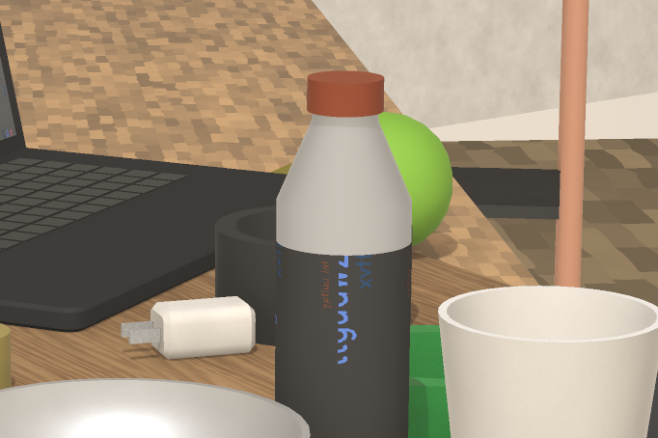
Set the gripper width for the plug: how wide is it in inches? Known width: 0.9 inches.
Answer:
0.9 inches wide.
